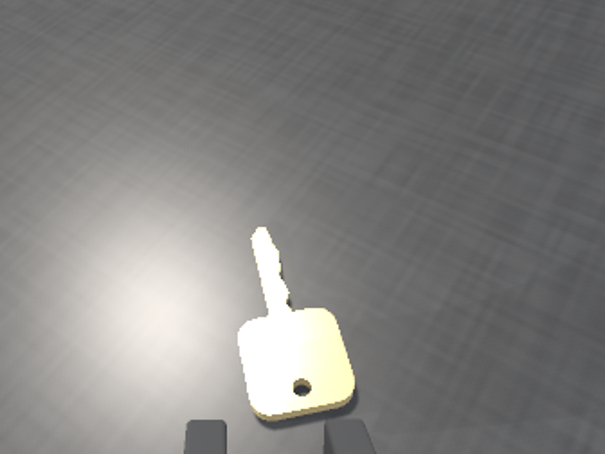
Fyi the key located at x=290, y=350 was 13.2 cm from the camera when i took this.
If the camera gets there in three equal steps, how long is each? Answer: 4.4 cm
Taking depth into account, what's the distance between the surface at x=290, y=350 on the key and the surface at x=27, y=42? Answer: 14.6 cm
